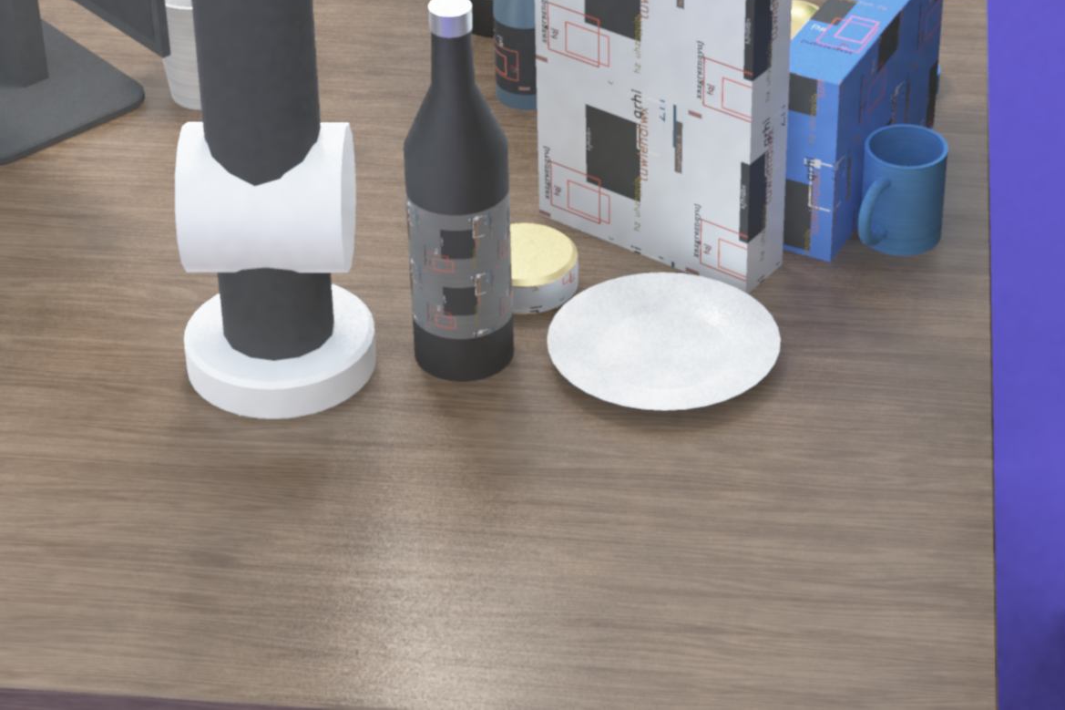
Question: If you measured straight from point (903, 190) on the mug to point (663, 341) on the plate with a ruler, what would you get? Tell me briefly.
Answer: Close to 0.23 m.

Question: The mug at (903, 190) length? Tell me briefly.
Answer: Estimated 0.1 m.

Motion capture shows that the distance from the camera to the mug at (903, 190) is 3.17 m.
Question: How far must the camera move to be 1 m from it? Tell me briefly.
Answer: It works out to 2.17 m.

